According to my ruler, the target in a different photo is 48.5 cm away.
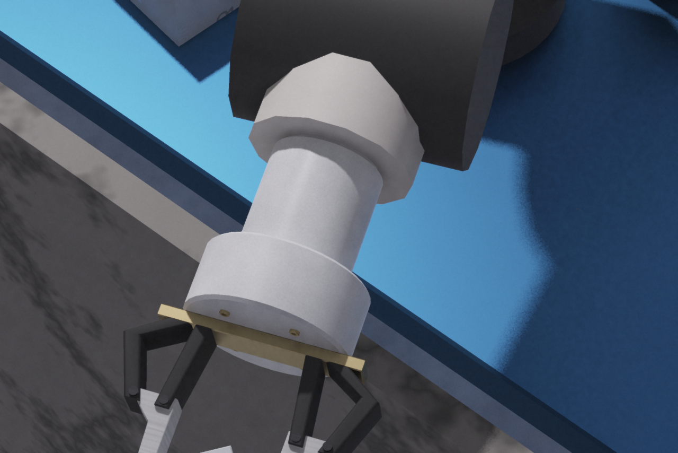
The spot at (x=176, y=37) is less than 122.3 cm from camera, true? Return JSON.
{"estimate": false}

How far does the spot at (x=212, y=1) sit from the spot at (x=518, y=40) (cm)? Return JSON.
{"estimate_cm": 18.8}

